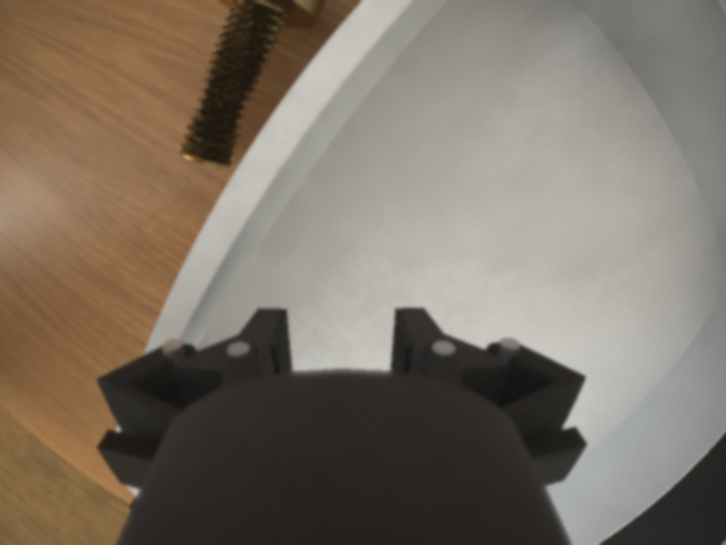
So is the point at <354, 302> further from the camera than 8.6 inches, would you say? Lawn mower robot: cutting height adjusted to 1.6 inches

nope

